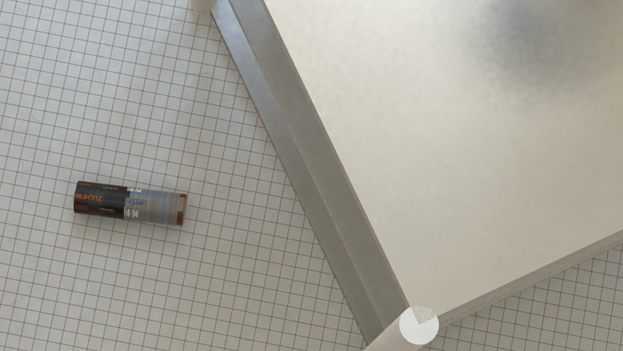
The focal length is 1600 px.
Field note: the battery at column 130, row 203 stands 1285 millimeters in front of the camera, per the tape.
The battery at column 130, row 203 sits 1285 millimeters from the camera.
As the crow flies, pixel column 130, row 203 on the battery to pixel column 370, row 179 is 370 millimeters.
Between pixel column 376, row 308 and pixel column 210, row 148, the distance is 266 millimeters.
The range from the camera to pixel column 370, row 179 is 963 millimeters.
